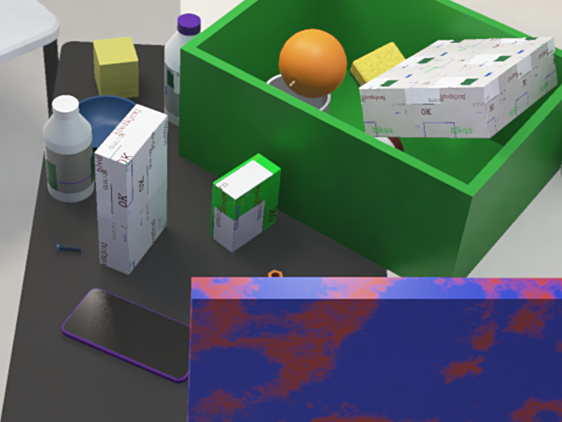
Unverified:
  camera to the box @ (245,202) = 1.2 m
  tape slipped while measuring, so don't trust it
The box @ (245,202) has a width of 0.1 m.
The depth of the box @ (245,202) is 1.46 m.
